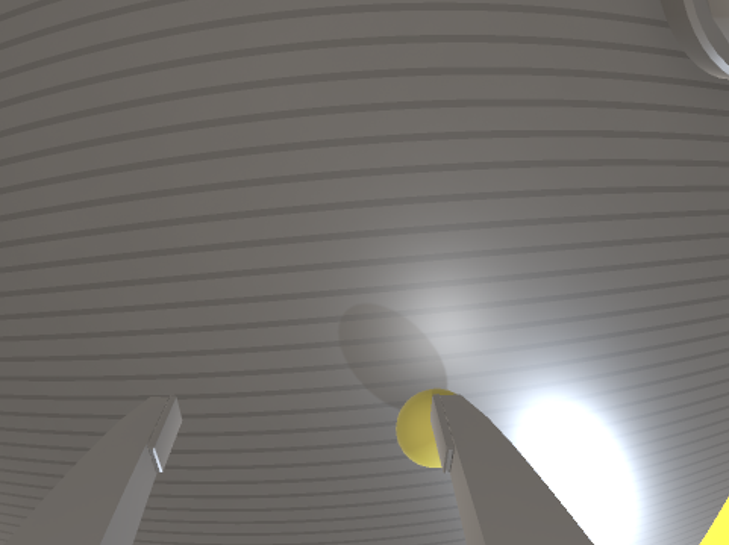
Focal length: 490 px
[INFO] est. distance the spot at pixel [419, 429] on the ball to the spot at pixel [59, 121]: 21.3 cm
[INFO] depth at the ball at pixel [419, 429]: 21.7 cm
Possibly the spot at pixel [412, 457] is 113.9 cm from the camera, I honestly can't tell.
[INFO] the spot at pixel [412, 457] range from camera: 22.2 cm
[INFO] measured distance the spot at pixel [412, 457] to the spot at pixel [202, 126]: 17.7 cm
